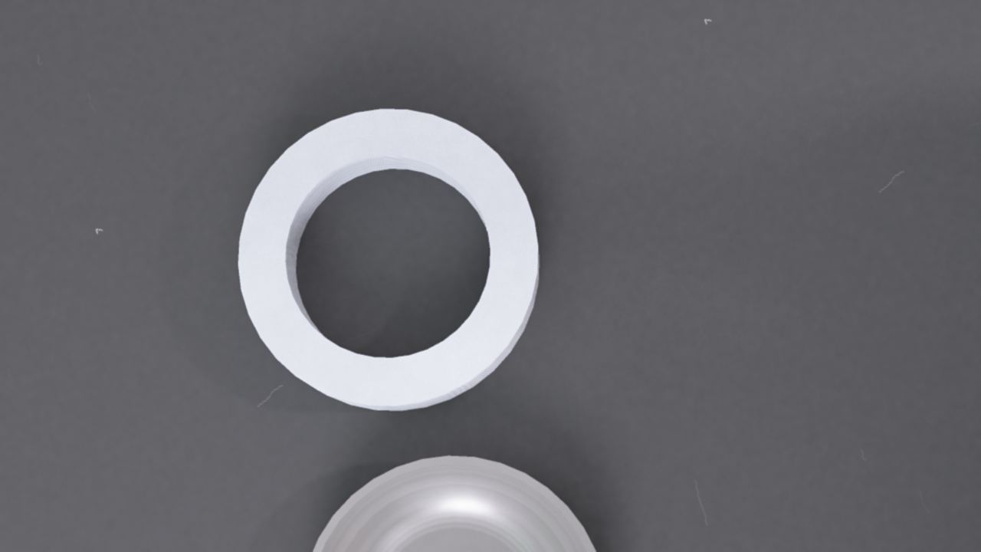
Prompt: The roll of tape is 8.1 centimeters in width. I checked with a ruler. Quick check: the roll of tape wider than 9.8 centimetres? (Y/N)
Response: N

